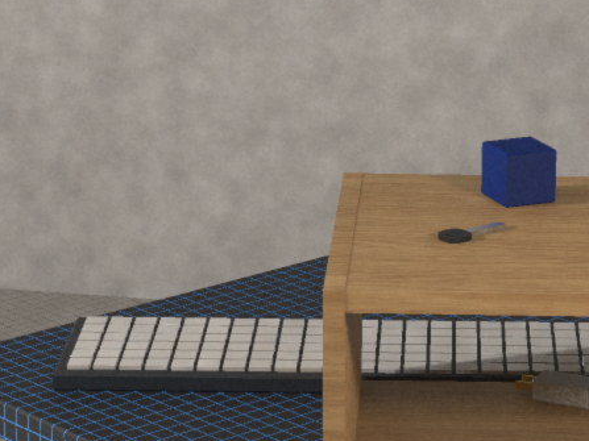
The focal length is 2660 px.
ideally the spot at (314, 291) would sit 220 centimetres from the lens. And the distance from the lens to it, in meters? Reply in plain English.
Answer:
I'd estimate 2.18 meters.
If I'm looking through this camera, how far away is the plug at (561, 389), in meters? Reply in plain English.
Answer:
About 1.88 meters from the camera.
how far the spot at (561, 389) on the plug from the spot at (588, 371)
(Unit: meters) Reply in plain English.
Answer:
Straight line: 0.07 meters.
